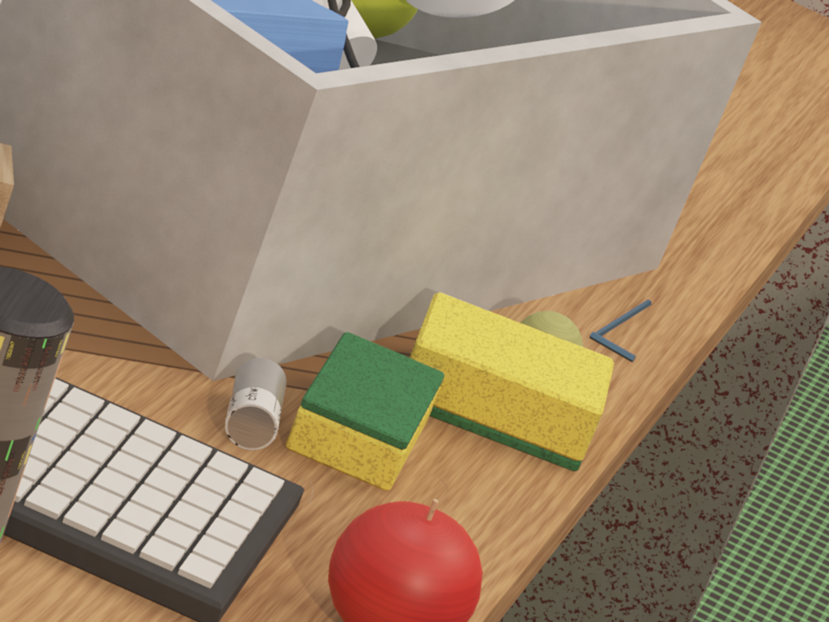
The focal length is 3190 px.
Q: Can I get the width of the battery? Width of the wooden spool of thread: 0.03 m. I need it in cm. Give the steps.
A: Depth ≈ 157.0 cm
Edges: (230, 398), (281, 409)
Apparent span = √((281 - 230)² + (409 - 398)²) = 52 px
Real span = depth × apparent span / focal length = 157.0 × 52 / 3190 = 2.6 cm
